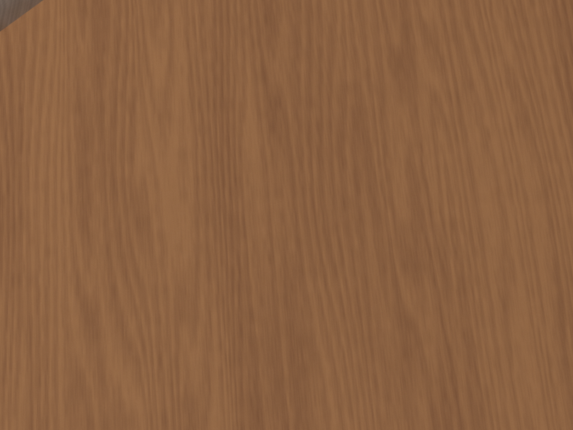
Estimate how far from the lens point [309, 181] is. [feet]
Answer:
~4.5 ft
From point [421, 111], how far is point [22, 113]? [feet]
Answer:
~0.6 ft
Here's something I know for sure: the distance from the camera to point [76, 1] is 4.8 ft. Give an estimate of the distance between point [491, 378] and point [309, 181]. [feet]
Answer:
~0.5 ft
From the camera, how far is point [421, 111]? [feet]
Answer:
~4.6 ft
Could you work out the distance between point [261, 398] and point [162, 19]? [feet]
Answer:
~0.8 ft
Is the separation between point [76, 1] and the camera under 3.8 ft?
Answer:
no
